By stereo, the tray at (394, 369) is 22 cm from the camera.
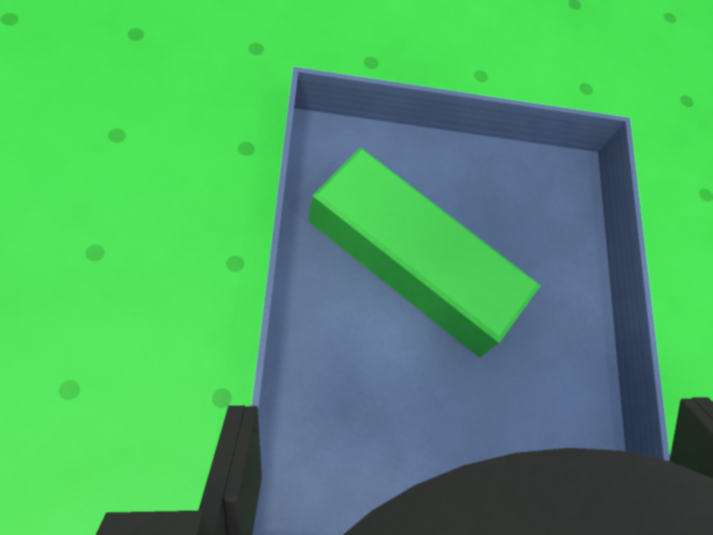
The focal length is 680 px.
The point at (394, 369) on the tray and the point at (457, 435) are 2.9 cm apart.
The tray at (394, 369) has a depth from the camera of 22 cm.
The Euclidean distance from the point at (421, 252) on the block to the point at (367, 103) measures 6.6 cm.
